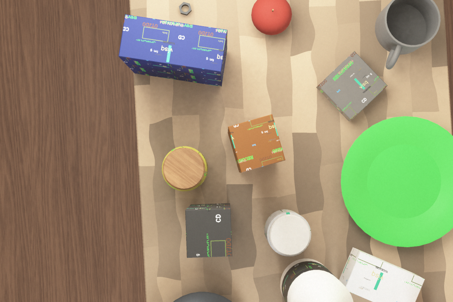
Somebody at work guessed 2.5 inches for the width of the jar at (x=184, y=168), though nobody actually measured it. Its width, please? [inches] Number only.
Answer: 2.8
